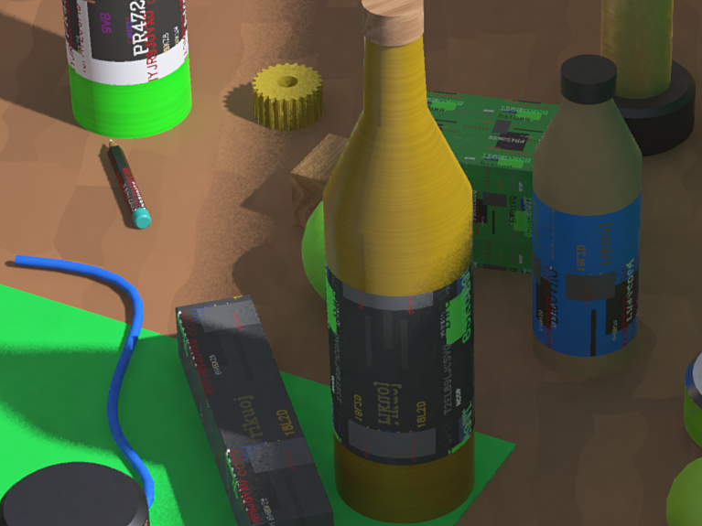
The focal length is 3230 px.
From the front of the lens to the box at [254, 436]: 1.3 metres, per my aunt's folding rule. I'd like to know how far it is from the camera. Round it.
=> The answer is 1.3 metres.
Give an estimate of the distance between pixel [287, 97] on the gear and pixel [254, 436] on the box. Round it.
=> 0.3 metres
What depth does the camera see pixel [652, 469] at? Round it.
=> Depth: 1.3 metres.
